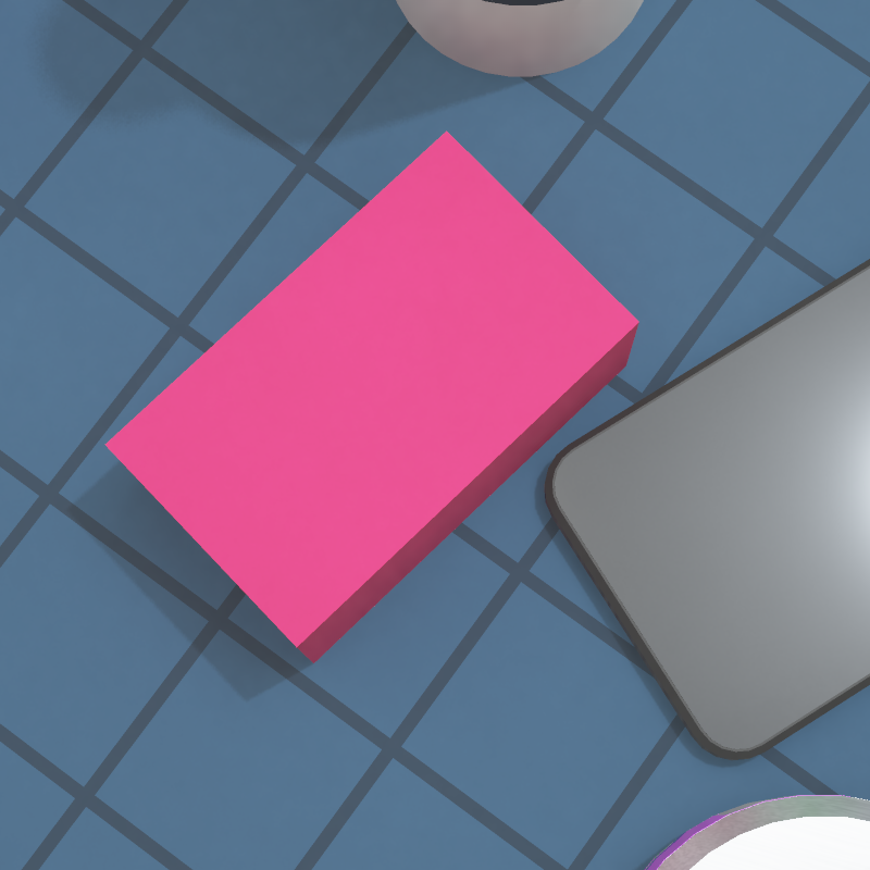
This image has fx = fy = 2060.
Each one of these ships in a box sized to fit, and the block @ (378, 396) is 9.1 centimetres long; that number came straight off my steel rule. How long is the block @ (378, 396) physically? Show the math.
Real size: about 9.1 cm (from the question)
Answer: 9.1 cm
